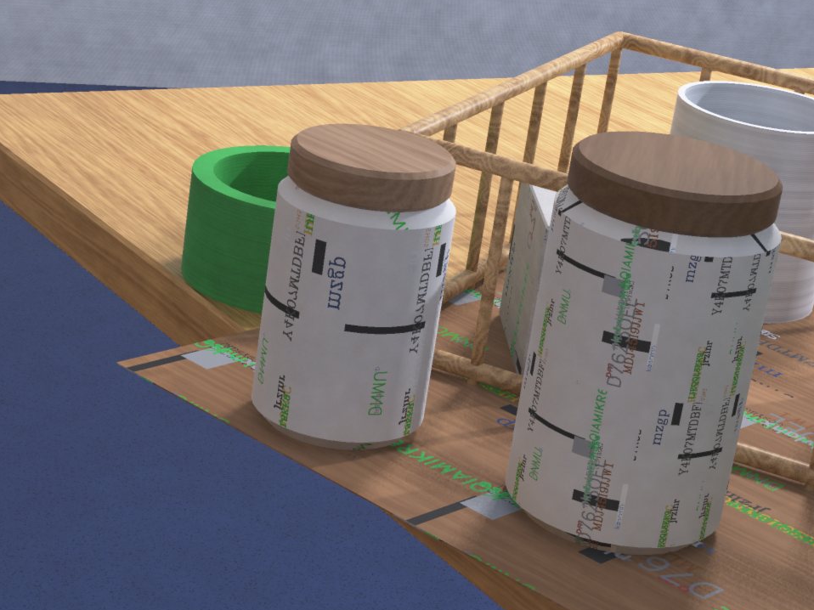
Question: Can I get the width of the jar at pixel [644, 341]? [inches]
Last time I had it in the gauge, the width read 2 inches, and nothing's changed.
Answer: 2 inches wide.

